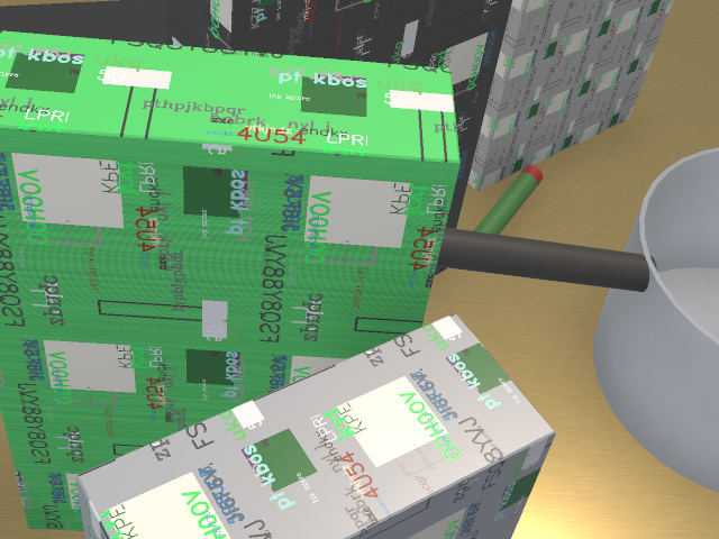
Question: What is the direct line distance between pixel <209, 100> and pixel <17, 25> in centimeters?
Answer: 54

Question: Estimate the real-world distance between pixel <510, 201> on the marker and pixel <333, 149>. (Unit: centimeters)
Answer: 41.4

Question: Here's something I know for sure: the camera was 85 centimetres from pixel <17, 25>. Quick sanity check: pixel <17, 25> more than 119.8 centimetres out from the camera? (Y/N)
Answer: N

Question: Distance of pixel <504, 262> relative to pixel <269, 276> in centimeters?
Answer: 18.5

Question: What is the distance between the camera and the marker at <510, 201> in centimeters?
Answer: 76.3

